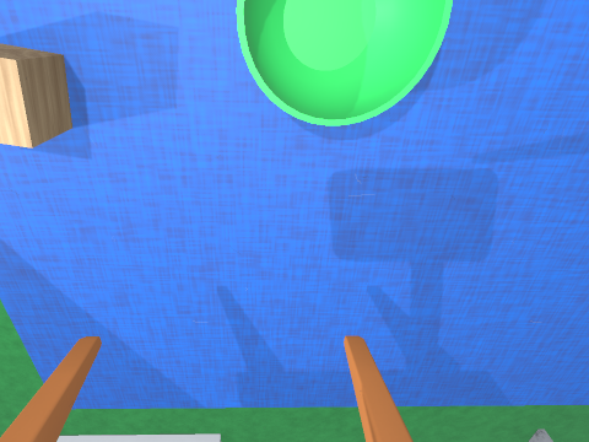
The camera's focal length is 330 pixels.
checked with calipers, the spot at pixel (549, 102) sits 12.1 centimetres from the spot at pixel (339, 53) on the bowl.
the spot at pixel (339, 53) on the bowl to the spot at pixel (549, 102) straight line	12.1 centimetres
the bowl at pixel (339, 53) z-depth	16.4 centimetres
